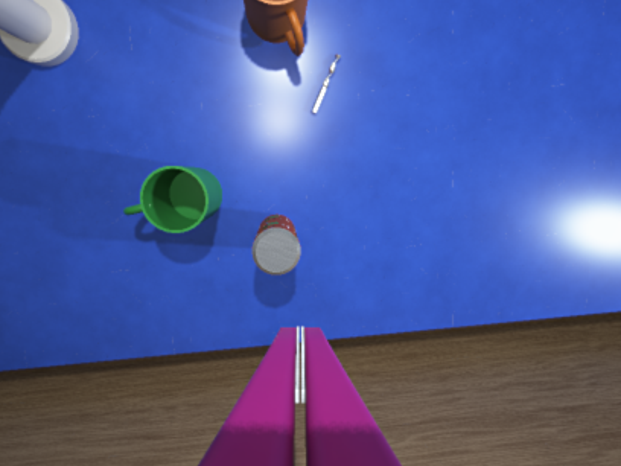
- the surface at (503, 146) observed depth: 0.52 meters.
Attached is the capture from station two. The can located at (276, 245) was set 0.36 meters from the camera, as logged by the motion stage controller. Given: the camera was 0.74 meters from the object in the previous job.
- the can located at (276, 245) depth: 0.36 meters.
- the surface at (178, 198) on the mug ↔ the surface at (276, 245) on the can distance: 0.18 meters.
